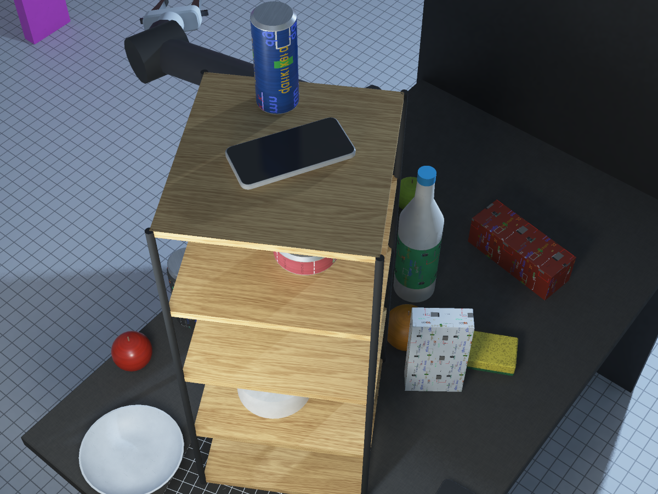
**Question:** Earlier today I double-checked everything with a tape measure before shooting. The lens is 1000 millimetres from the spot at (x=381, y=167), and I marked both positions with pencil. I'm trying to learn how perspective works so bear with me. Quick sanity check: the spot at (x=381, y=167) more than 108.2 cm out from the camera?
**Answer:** no

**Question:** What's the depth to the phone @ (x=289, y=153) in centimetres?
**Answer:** 100.3 cm

